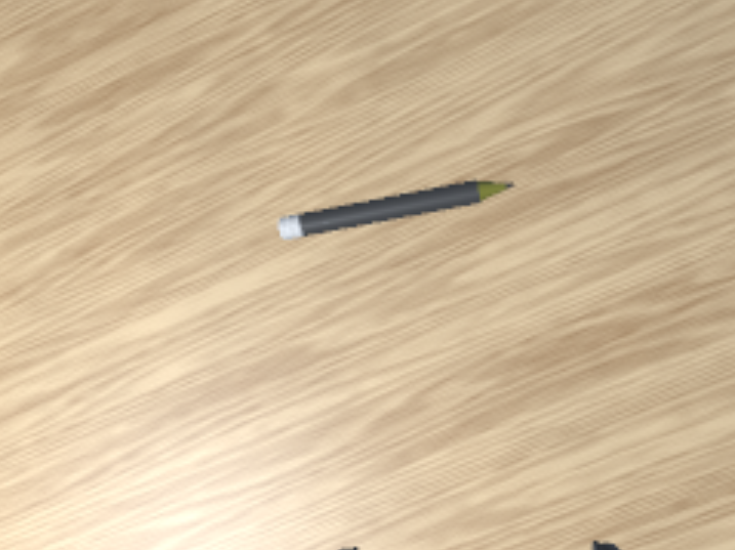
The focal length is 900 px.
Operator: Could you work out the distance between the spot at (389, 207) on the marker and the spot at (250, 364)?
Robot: Approximately 10.5 centimetres.
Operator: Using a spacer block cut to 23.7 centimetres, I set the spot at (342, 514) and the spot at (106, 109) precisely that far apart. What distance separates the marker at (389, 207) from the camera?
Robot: Approximately 42.6 centimetres.
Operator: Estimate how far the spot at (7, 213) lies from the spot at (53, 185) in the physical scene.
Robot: Approximately 2.9 centimetres.
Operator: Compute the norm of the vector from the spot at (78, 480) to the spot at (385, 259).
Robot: Approximately 19.7 centimetres.
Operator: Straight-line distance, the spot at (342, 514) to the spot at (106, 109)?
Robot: 23.7 centimetres.
